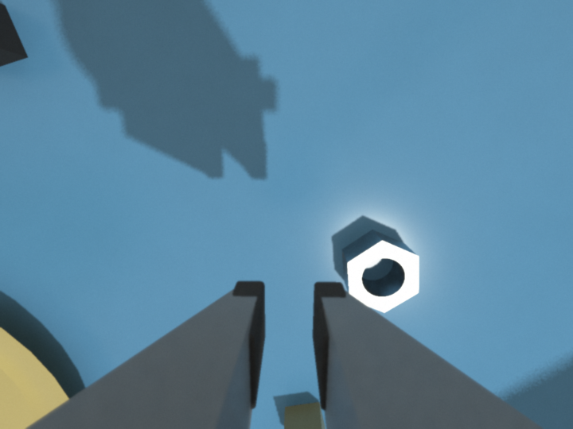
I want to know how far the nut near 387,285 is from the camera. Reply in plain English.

The depth of the nut near 387,285 is 0.168 m.

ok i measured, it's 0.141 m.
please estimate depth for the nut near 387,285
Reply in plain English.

The depth of the nut near 387,285 is 0.141 m.

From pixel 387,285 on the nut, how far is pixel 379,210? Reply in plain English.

The direct distance between pixel 387,285 on the nut and pixel 379,210 works out to 0.038 m.

